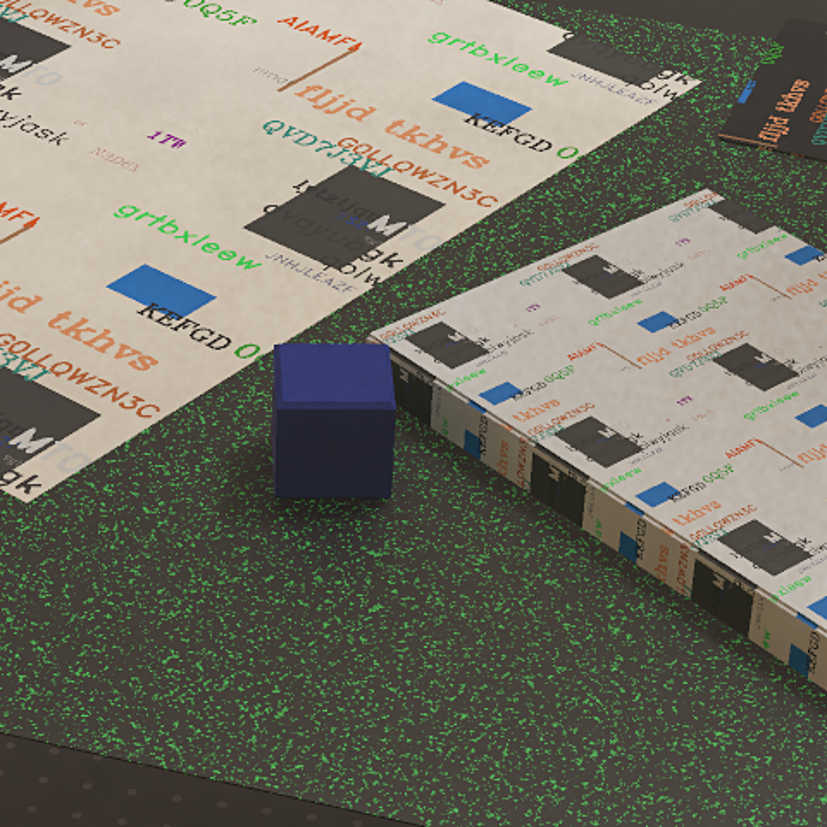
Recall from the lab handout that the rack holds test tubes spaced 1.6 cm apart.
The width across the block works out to 2.9 cm.
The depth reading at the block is 78.2 cm.
